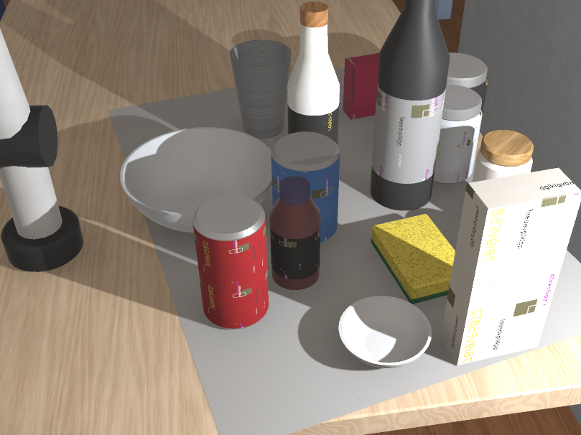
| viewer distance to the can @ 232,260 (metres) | 0.64 |
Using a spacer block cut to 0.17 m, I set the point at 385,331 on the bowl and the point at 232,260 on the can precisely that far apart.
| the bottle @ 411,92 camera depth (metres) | 0.75 |
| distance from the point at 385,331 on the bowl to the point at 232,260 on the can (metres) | 0.17 |
